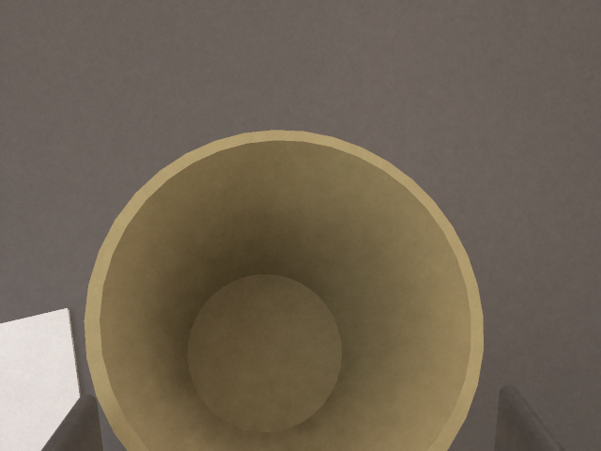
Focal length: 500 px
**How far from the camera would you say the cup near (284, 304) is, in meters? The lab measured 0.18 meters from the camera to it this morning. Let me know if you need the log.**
0.18 meters.

